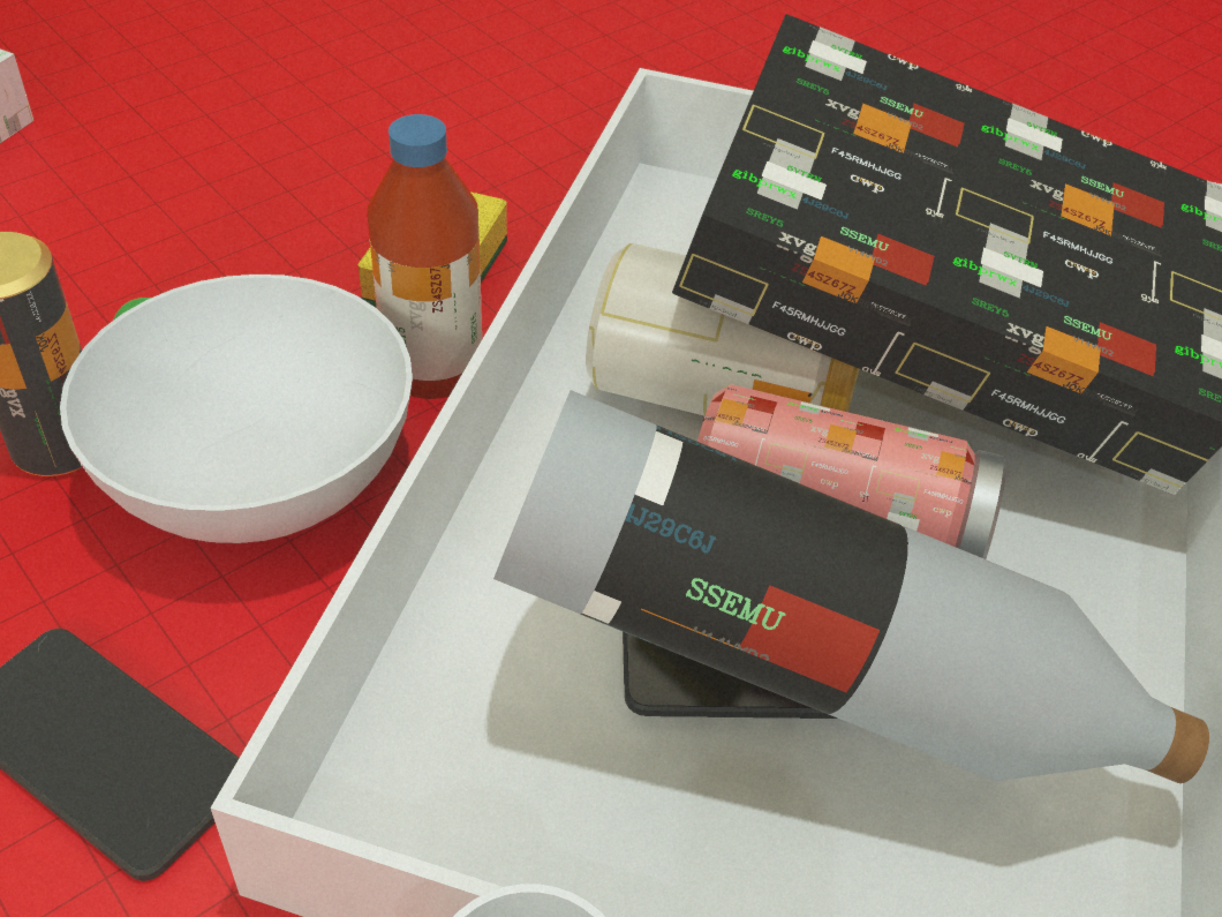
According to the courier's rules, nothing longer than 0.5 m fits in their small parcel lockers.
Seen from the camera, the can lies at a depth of 0.68 m.
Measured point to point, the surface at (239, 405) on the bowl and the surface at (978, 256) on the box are 0.42 m apart.
